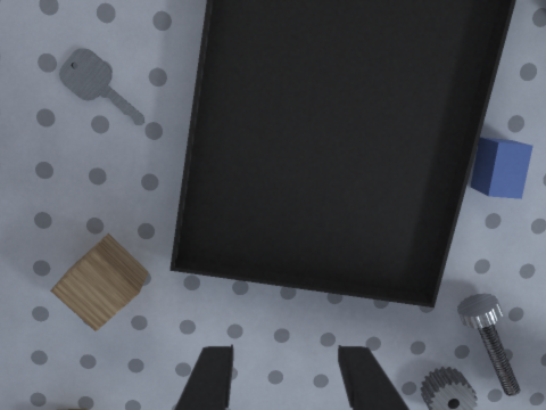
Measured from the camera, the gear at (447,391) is 0.388 meters away.
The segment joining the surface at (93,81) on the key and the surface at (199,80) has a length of 0.07 meters.
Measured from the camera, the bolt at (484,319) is 0.367 meters away.
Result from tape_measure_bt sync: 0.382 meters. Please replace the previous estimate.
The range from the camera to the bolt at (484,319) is 0.382 meters.
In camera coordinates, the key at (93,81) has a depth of 0.35 meters.
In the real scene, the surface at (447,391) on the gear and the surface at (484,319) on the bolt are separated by 0.066 meters, point to point.
